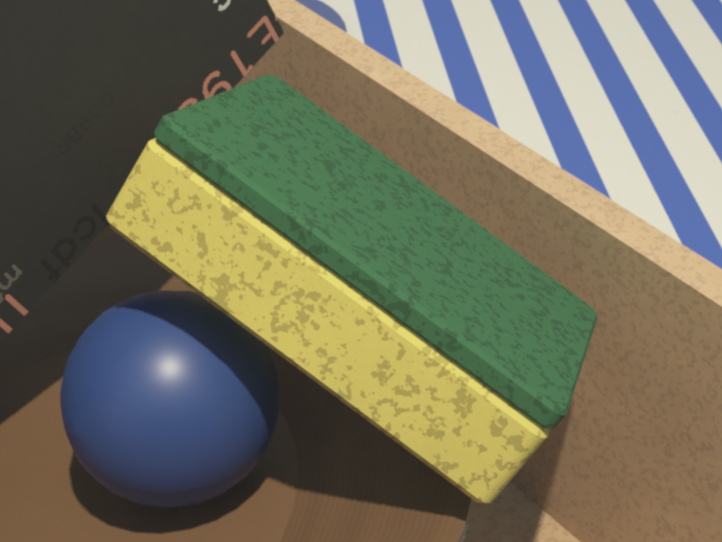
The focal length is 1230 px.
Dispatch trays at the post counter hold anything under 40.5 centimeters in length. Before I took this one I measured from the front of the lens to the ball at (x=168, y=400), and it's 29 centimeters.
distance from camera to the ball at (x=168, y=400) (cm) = 29
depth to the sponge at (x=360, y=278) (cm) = 26.7
